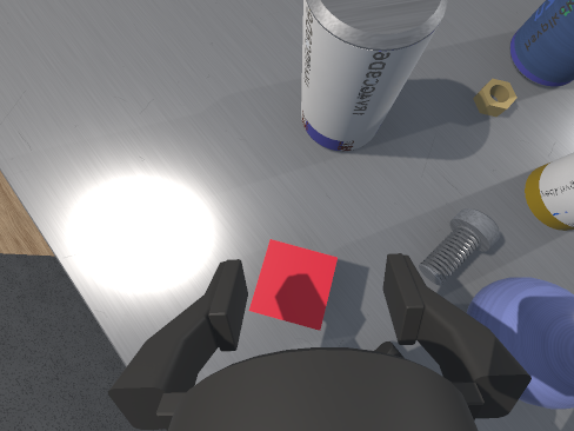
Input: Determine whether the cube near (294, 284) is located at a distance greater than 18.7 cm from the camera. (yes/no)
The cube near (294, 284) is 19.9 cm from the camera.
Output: yes
